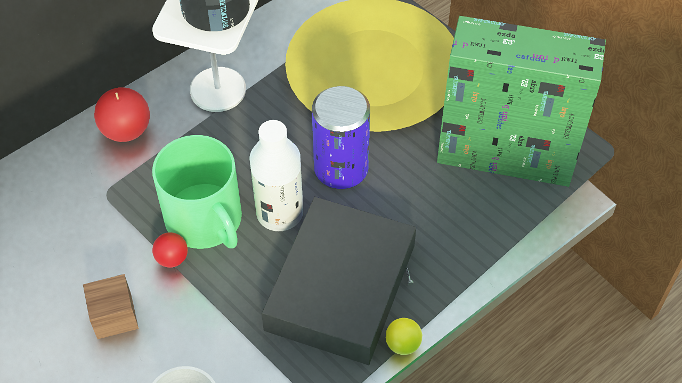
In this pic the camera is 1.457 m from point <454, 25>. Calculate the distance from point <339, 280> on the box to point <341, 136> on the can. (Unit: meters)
0.125 m
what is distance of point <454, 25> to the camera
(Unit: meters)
1.457 m
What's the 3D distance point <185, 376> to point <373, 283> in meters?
0.183 m
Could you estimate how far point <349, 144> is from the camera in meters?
0.96 m
